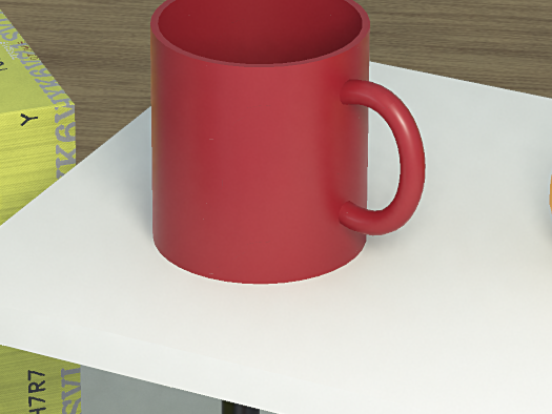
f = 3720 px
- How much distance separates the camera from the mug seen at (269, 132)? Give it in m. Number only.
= 1.44
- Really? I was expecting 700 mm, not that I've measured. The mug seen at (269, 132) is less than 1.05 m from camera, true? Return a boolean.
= False
